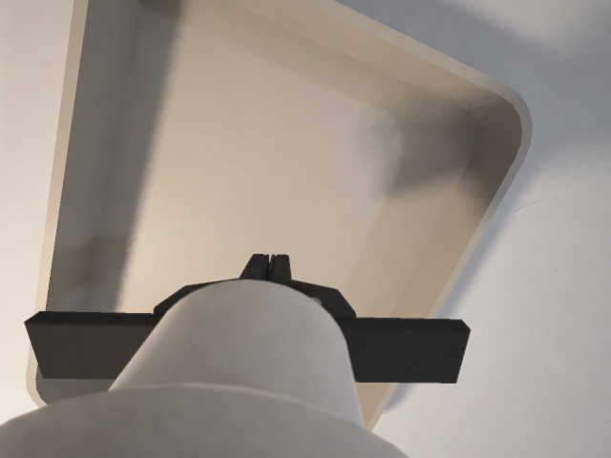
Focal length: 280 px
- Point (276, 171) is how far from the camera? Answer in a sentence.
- Point (276, 171) sits about 0.186 meters away.
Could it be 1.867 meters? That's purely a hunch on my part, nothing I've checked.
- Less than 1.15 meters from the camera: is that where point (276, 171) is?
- Yes
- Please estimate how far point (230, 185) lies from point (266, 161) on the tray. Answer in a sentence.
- It comes to 0.029 meters.
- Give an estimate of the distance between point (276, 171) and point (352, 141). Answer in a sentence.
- The distance is about 0.055 meters.
